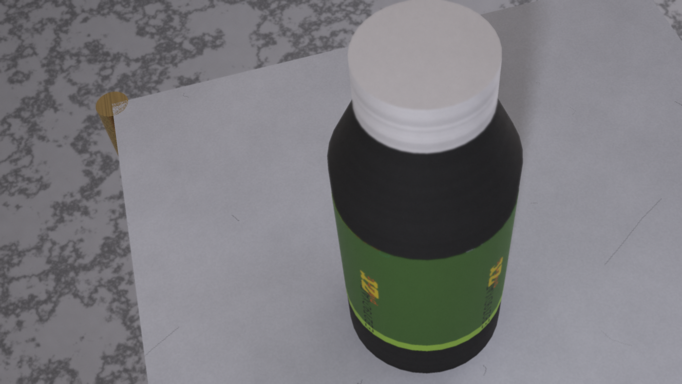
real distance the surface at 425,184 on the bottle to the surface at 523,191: 10.7 centimetres
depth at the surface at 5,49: 222.7 centimetres
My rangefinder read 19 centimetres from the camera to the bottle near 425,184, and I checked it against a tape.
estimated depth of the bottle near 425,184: 19 centimetres
